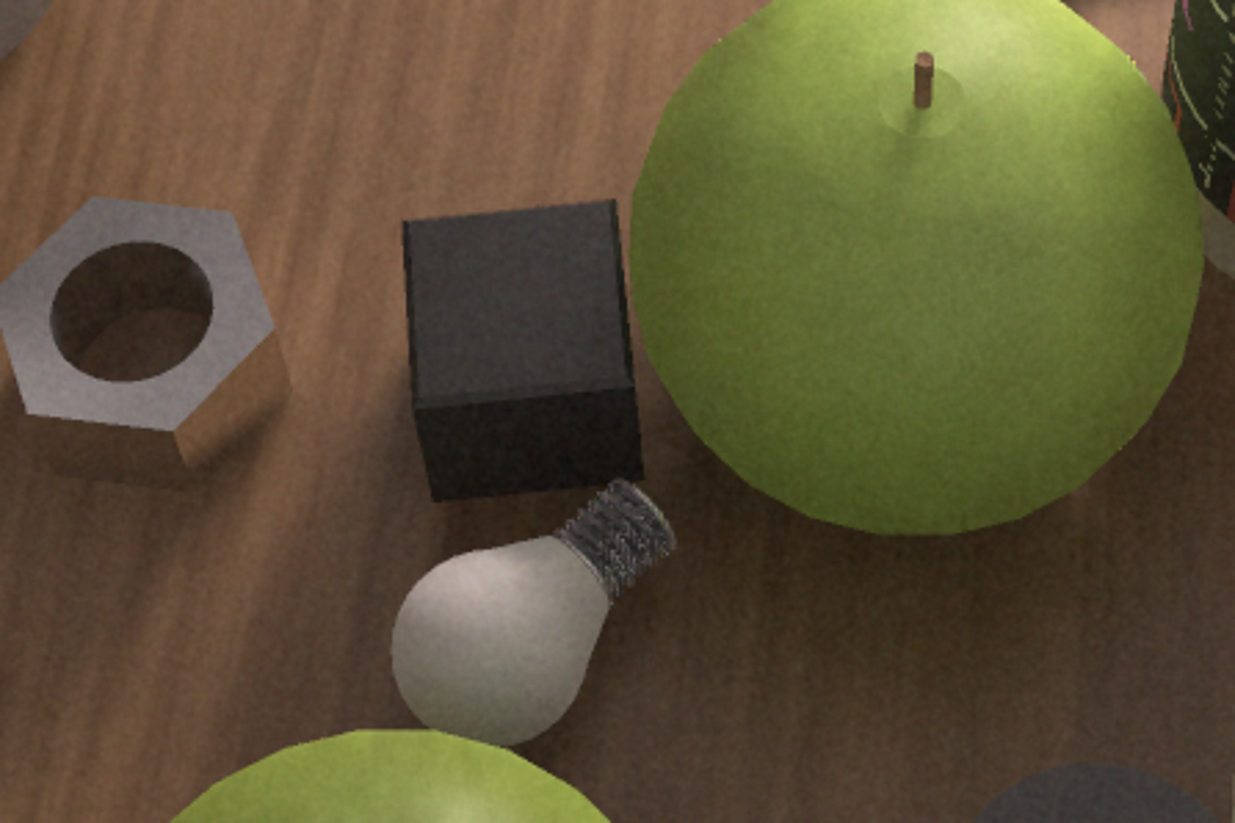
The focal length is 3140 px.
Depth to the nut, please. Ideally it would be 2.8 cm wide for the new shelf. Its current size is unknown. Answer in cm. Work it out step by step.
Actual span ≈ 3.7 cm
Opposite edges: (21, 384), (262, 304)
Span in pixels = √((262 - 21)² + (384 - 304)²) = 254 px
Distance = focal length × actual span / span in pixels = 3140 × 3.7 / 254 = 45.7 cm
